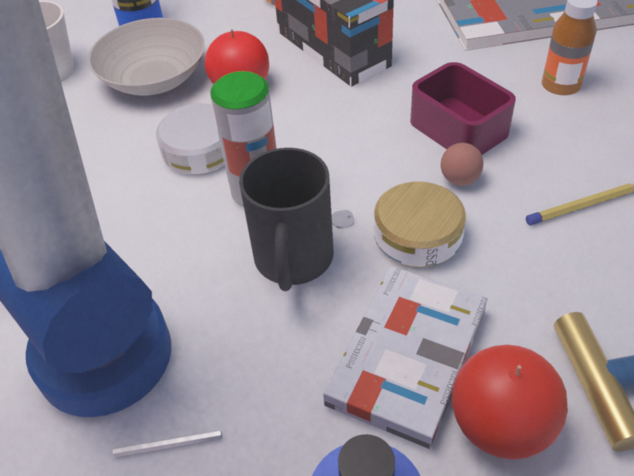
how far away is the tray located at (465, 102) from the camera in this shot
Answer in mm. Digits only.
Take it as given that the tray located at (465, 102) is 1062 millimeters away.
1062

